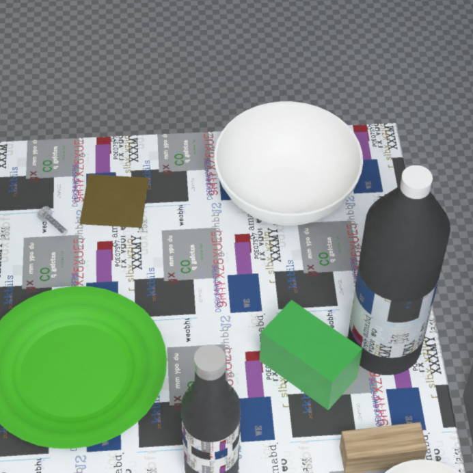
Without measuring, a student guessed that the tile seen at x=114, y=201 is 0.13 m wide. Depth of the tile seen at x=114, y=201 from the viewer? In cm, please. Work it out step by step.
Real span: about 7.7 cm
Edges: (84, 199), (144, 202)
Span in the image = sqrt((144 - 84)^2 + (202 - 199)^2) = 60 px
Focal length: about 1250 px
Depth = focal length * real span / span in the image = 1250 * 7.7 / 60 = 160.4 cm
